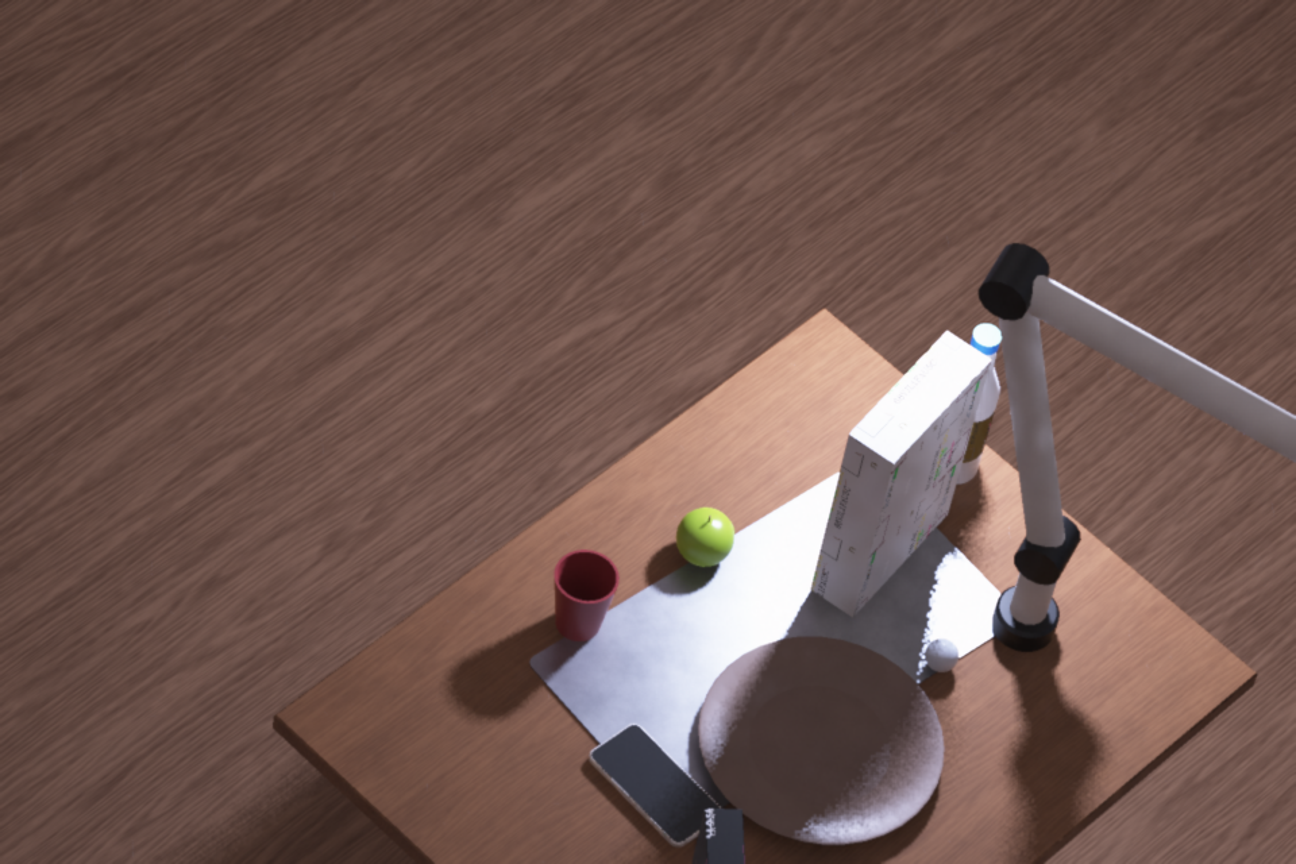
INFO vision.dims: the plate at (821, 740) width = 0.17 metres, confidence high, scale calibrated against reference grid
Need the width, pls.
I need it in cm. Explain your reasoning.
Actual span ≈ 17.0 cm (given)
No estimate is needed, so the answer is 17.0 cm.
